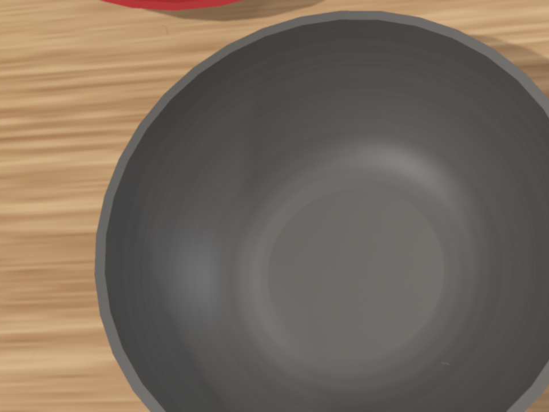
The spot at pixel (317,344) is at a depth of 0.275 metres.
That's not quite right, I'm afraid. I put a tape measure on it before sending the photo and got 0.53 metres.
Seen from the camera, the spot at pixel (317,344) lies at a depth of 0.53 metres.
